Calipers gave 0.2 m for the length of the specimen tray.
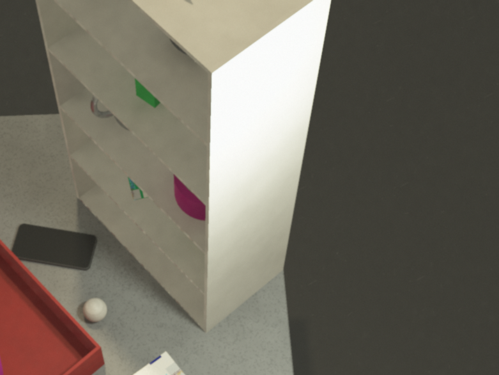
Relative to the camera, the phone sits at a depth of 1.73 m.
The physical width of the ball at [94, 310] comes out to 0.04 m.
